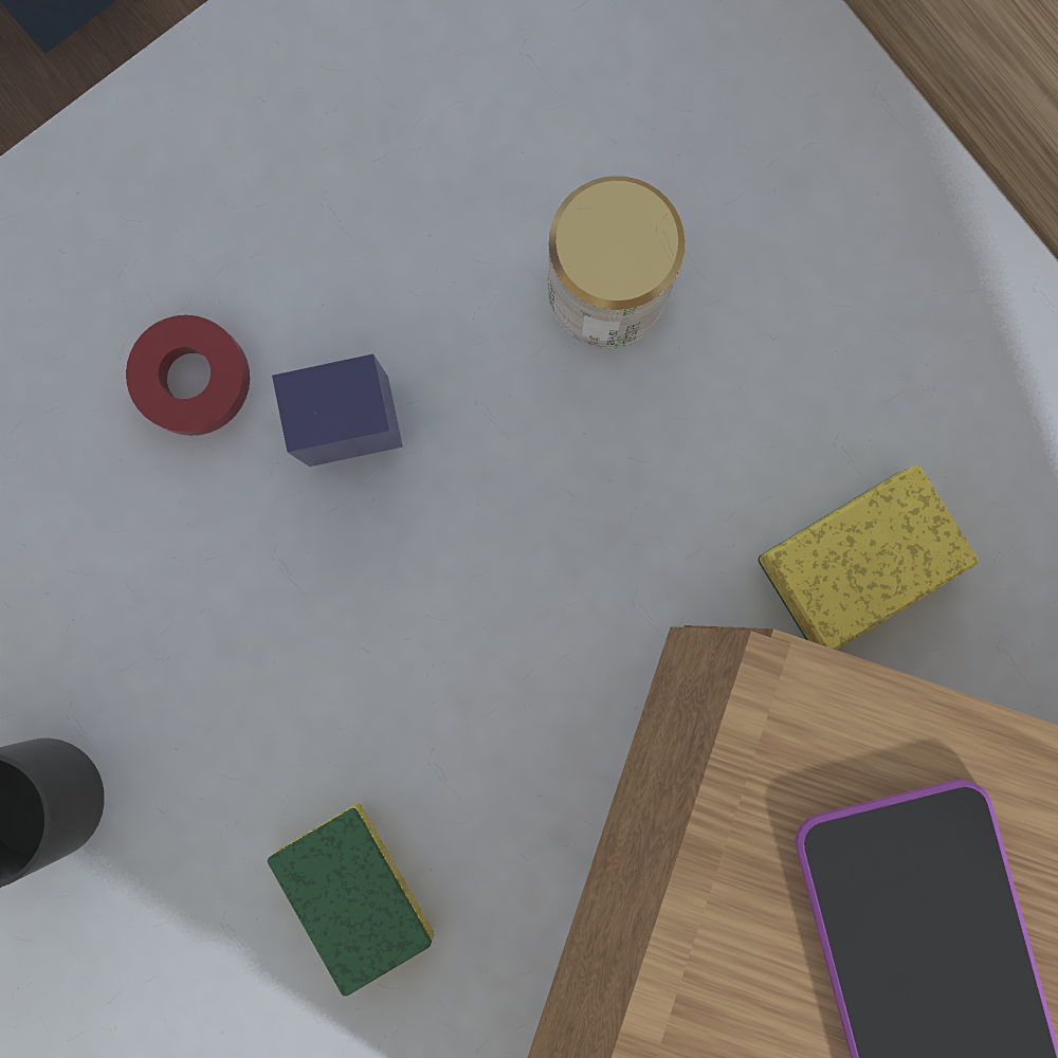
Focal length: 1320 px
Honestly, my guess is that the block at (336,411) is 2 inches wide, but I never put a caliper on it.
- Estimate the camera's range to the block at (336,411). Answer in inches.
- approximately 29.4 inches
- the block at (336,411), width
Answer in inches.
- approximately 2.5 inches
